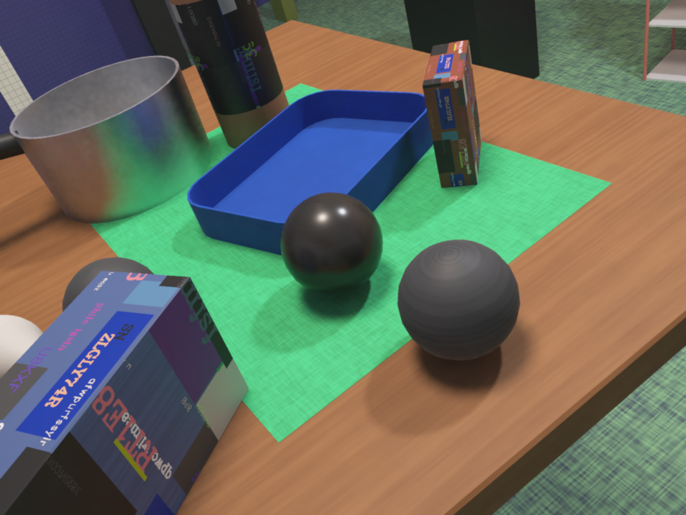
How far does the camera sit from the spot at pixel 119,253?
54.4 centimetres
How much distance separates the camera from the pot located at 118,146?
55.1 centimetres
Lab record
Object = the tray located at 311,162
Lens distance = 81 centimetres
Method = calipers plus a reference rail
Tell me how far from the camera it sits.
81 centimetres
